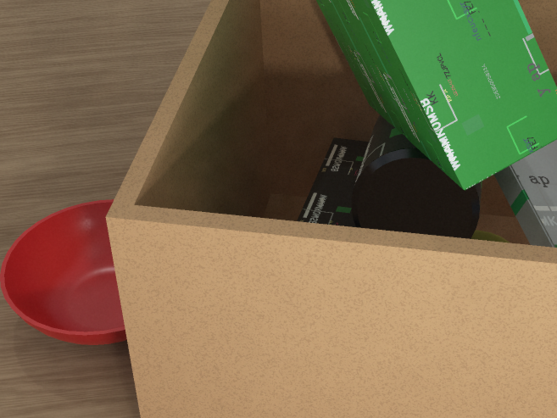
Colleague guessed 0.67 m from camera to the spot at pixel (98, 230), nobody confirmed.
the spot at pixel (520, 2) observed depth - 0.77 m
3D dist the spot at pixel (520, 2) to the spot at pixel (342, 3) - 0.19 m
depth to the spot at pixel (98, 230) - 0.86 m
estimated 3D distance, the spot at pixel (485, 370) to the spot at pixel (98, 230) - 0.37 m
